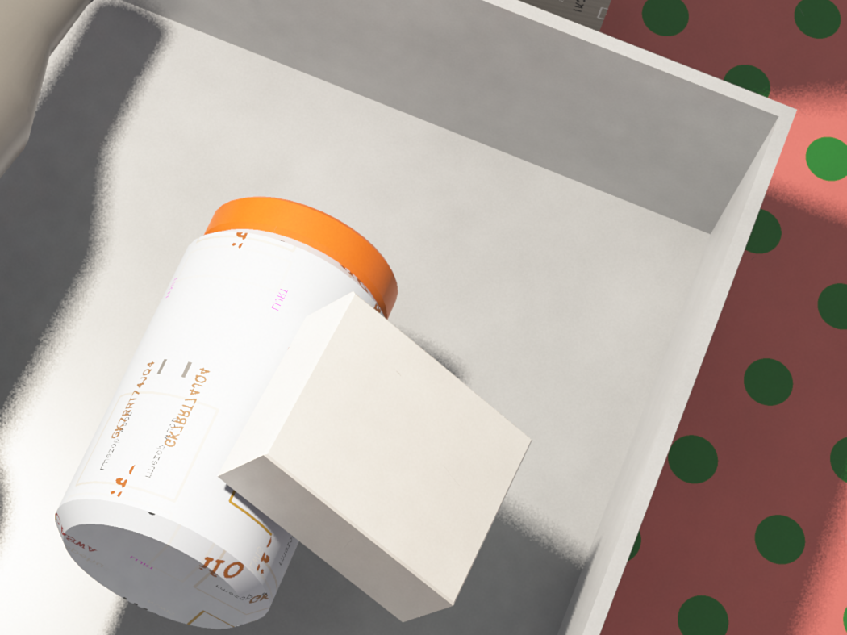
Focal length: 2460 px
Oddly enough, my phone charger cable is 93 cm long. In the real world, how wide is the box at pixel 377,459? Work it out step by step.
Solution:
Depth ≈ 82.6 cm
Edges: (274, 375), (484, 540)
Apparent size = √((484 − 274)² + (540 − 375)²) = 267 px
True size = depth × apparent size / focal length = 82.6 × 267 / 2460 = 9.0 cm
